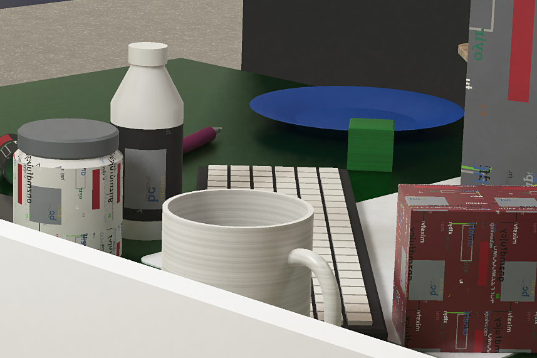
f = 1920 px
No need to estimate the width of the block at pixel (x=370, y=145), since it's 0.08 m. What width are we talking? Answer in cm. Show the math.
True size = 8.0 cm, as given
No estimate is needed, so the answer is 8.0 cm.
